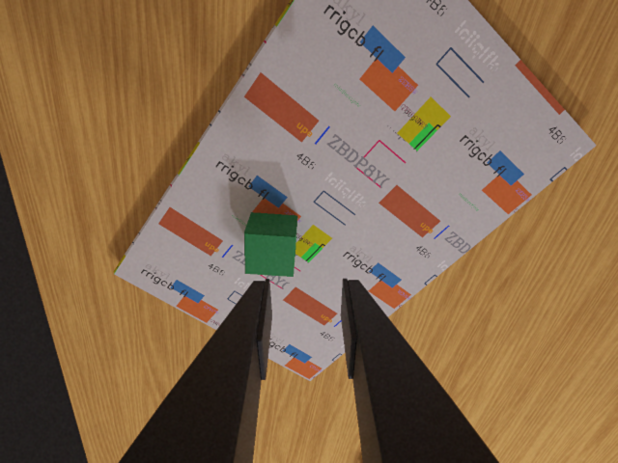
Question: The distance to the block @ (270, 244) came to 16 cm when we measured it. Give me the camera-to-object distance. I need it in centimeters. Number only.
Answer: 16

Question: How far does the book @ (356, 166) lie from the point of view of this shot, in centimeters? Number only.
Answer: 16

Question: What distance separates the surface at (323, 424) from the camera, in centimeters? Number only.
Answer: 27

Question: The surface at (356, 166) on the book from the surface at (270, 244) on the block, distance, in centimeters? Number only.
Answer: 5

